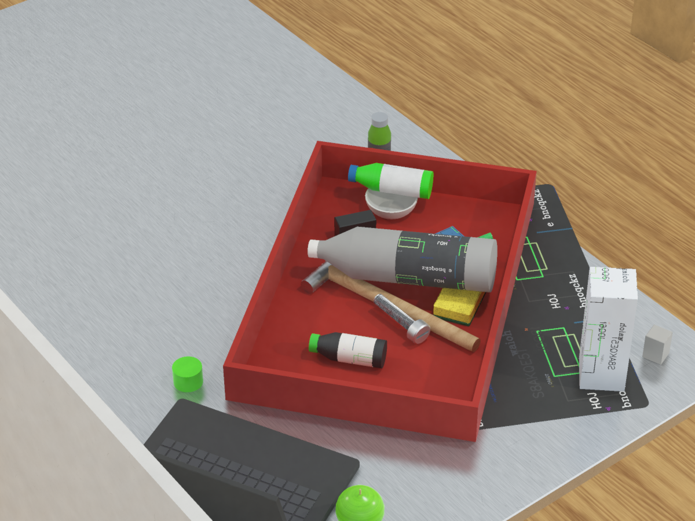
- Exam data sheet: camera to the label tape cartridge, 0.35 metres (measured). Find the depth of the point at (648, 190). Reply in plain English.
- Along the camera's viewing axis, the point at (648, 190) is 4.55 metres out.
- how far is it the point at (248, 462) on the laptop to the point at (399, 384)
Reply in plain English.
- Straight-line distance, the point at (248, 462) on the laptop to the point at (399, 384): 0.29 metres.
